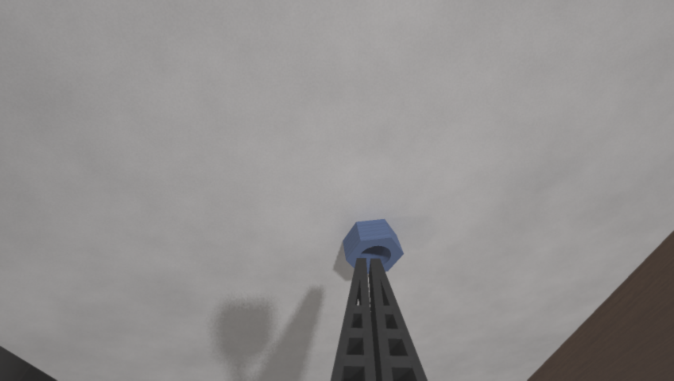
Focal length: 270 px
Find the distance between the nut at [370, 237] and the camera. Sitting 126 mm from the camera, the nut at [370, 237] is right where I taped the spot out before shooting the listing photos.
126 mm
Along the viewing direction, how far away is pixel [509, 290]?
189 mm
